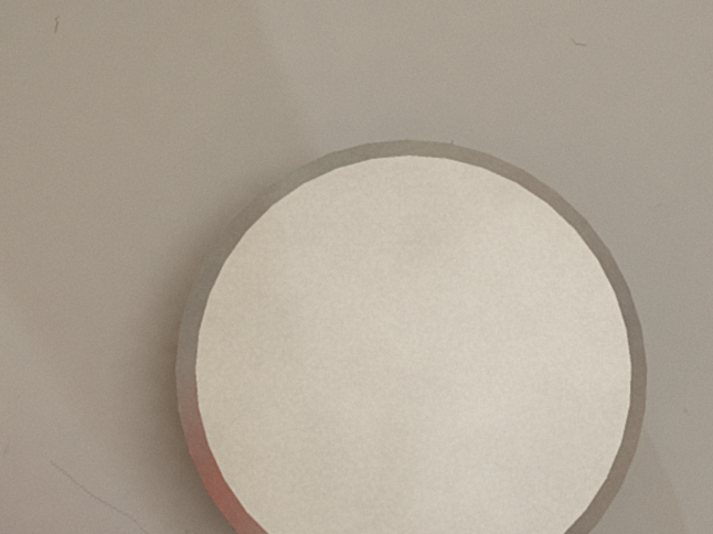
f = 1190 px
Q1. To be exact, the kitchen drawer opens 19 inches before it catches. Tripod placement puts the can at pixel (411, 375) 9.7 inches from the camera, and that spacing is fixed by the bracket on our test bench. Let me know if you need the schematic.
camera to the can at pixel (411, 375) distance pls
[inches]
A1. 9.7 inches.

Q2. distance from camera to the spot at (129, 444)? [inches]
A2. 11.1 inches.

